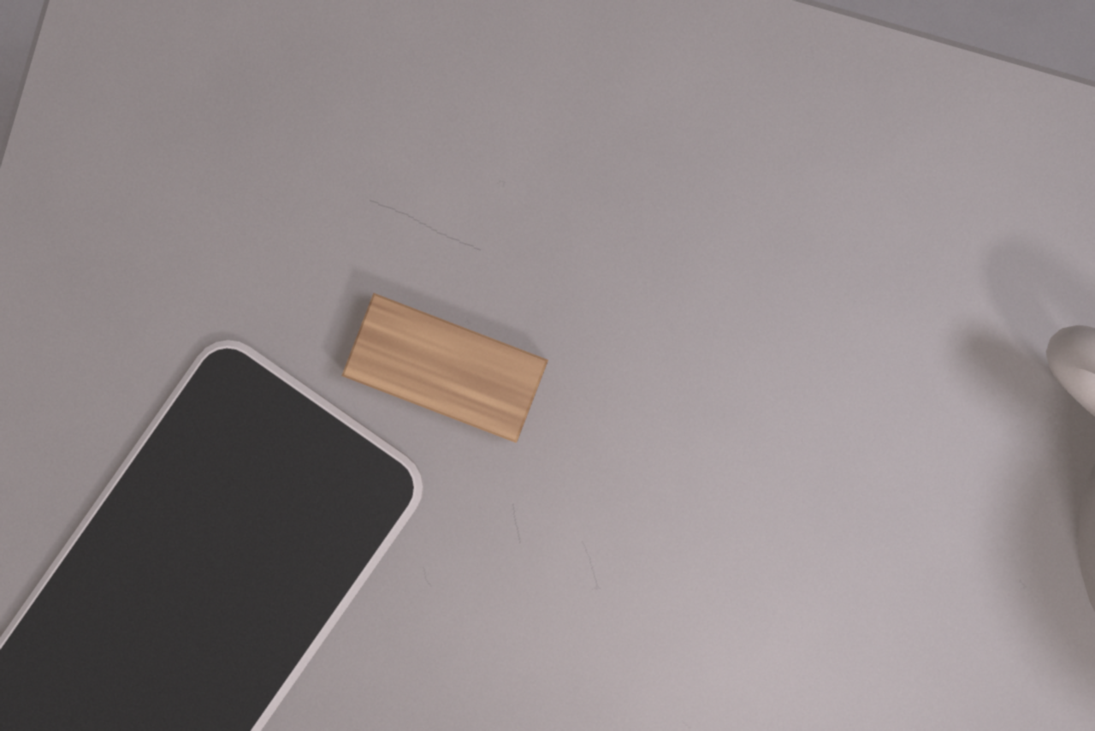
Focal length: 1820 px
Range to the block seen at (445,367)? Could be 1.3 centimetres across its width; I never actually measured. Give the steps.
Physical size: about 2.2 cm
Edges: (429, 409), (460, 326)
Apparent size = sqrt((460 - 429)^2 + (409 - 326)^2) = 89 px
Depth = focal length * physical size / apparent size = 1820 * 2.2 / 89 = 45.0 cm
